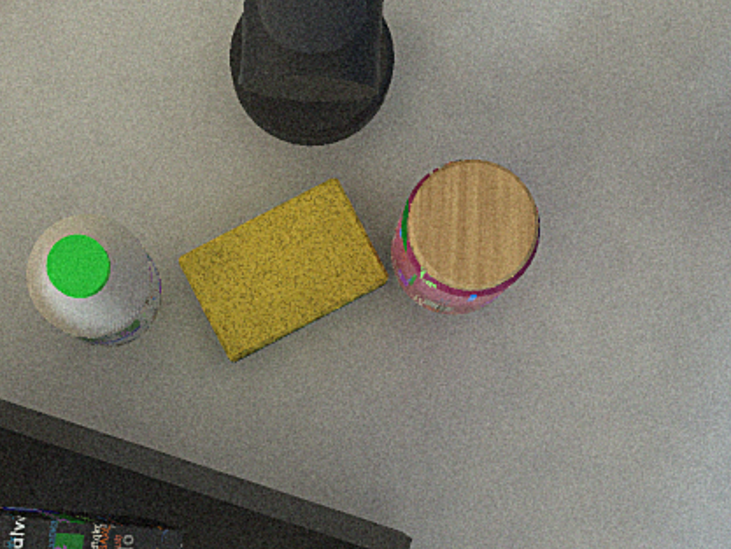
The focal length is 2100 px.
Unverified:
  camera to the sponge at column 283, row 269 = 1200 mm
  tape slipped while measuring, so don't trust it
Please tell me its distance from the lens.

1138 mm.

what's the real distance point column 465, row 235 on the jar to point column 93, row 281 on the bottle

181 mm.

